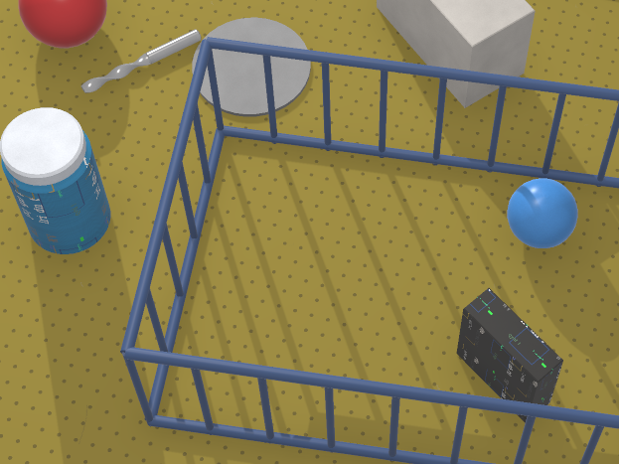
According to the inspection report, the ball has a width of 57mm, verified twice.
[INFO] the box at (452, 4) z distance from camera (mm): 1181
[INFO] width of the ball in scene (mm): 57
